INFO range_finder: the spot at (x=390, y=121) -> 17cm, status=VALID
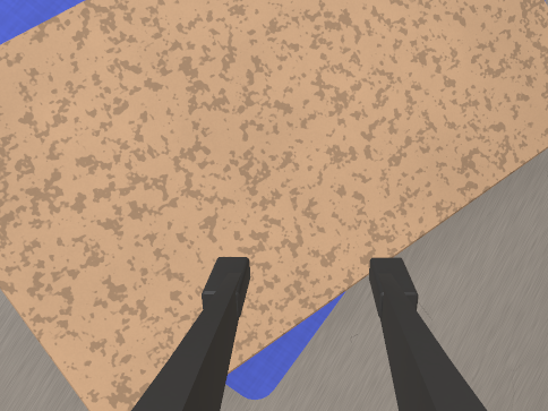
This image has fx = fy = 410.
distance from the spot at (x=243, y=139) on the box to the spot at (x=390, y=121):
6cm
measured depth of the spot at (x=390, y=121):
17cm
